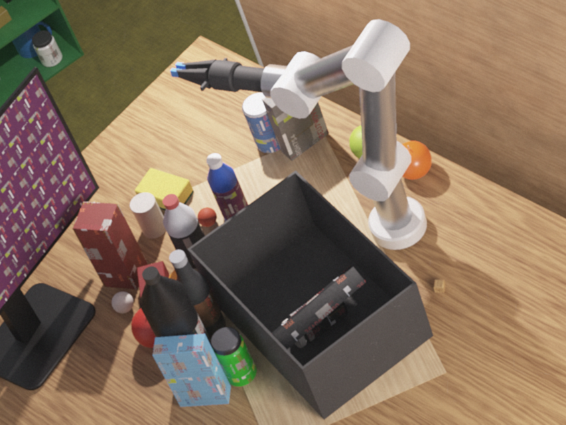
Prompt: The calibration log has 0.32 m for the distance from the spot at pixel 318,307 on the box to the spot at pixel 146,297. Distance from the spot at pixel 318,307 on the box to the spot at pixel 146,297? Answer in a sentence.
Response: It comes to 0.32 m.

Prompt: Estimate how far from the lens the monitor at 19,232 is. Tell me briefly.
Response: Depth: 3.36 m.

